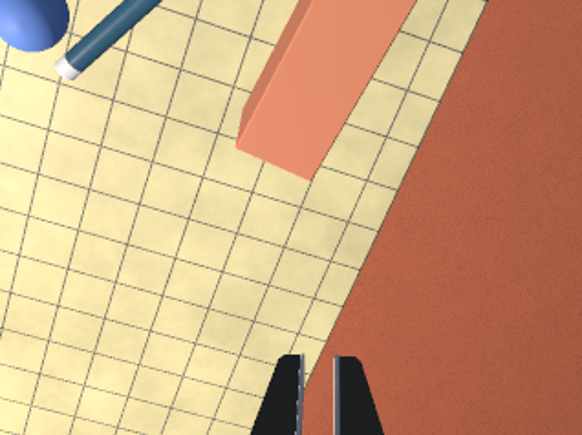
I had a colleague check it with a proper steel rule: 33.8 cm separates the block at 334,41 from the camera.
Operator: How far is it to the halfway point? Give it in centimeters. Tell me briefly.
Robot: Going by the figure you gave, it's 16.9 cm.
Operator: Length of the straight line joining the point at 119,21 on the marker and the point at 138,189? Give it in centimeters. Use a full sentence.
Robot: Measured in 3D, the distance from the point at 119,21 on the marker to the point at 138,189 is 10.3 cm.
